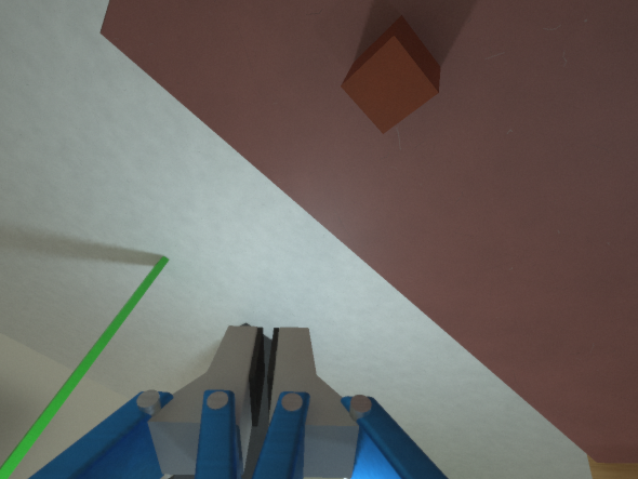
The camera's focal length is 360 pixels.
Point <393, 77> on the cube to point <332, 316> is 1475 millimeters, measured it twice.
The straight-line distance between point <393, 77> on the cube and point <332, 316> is 1475 millimeters.
